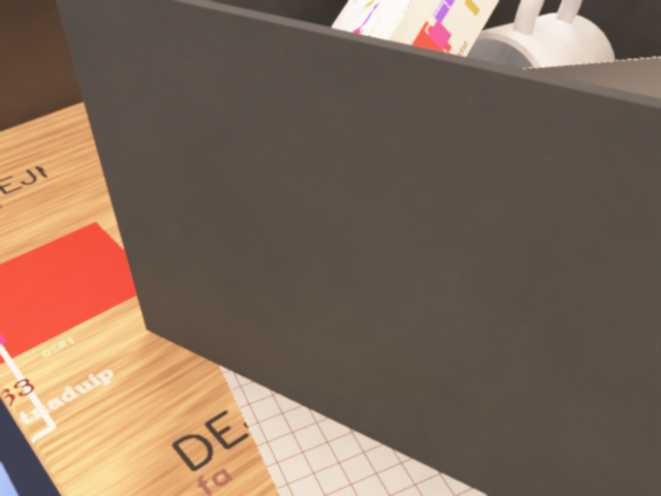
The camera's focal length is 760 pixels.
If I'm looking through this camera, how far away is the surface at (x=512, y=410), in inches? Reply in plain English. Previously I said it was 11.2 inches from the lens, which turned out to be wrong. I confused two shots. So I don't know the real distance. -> Roughly 12.9 inches.
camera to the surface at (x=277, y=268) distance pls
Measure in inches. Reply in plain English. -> 14.3 inches or so.
